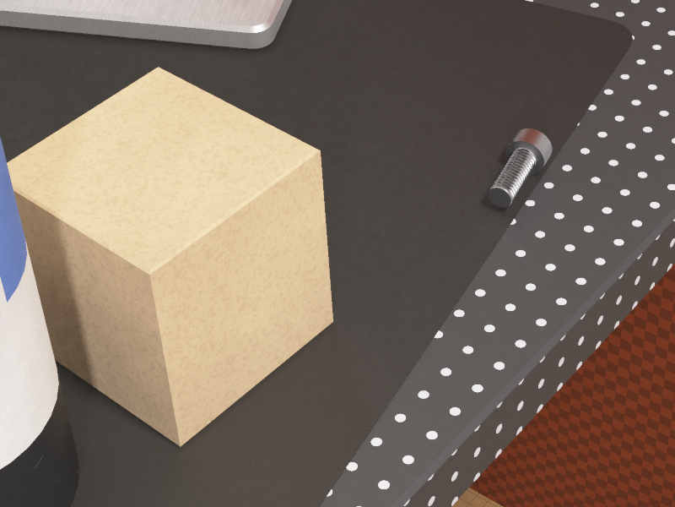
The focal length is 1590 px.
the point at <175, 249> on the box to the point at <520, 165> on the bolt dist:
17.3 centimeters
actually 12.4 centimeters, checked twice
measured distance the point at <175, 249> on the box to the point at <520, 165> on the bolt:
12.4 centimeters
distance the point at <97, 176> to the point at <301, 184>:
4.6 centimeters
